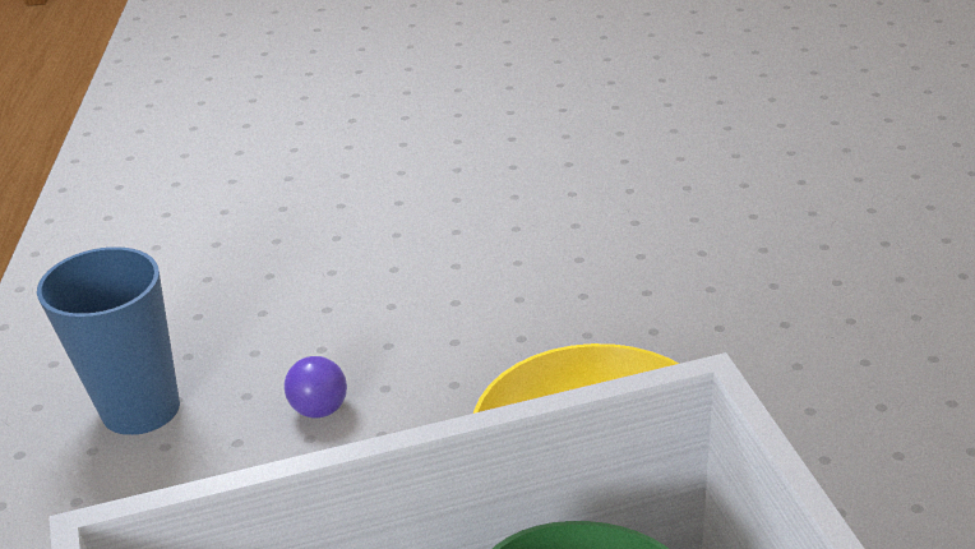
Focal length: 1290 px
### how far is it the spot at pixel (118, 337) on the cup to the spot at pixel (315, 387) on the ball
12.9 cm

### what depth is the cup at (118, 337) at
82.9 cm

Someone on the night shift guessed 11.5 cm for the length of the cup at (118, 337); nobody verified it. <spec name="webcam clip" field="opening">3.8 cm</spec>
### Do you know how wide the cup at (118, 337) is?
6.7 cm

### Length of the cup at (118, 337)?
12.6 cm

